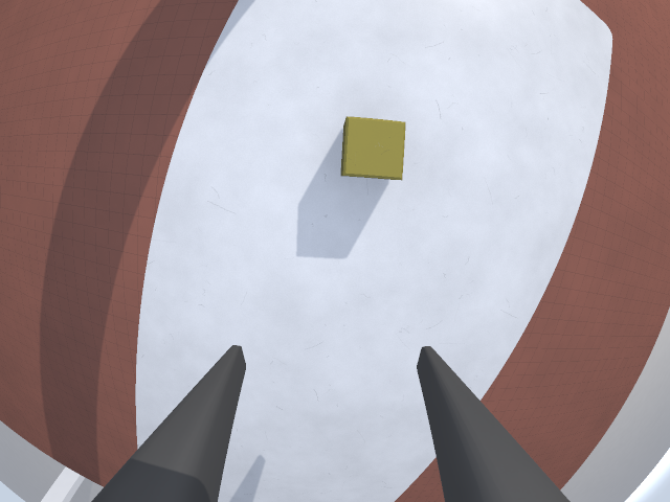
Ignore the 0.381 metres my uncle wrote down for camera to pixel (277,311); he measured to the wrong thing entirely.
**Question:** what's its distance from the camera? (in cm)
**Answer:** 21.6

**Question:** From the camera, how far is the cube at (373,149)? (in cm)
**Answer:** 15.9

